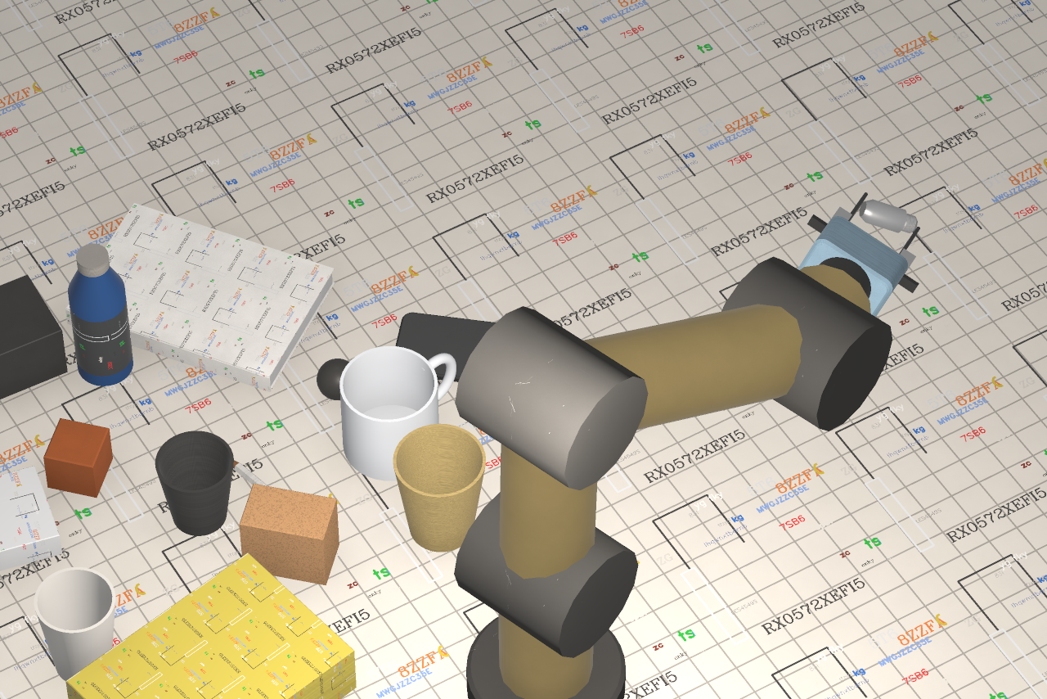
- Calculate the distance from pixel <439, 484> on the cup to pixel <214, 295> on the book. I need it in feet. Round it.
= 1
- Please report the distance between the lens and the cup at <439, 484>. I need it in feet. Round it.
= 13
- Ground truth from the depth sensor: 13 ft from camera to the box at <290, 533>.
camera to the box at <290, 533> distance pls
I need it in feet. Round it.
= 13
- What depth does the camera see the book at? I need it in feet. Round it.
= 14
